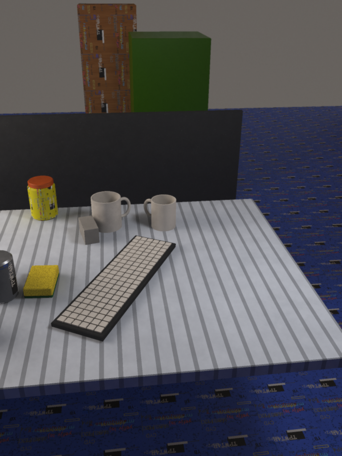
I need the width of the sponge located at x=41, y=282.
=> 2.9 inches.
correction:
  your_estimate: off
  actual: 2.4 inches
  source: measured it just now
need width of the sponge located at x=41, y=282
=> 2.4 inches.
